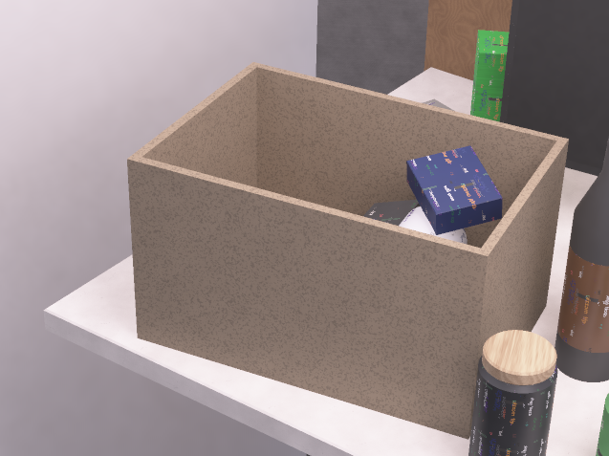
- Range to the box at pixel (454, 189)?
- 1.4 metres
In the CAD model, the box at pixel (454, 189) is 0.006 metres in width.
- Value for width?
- Roughly 0.08 metres. The 0.006 metres figure must have the wrong number or unit.
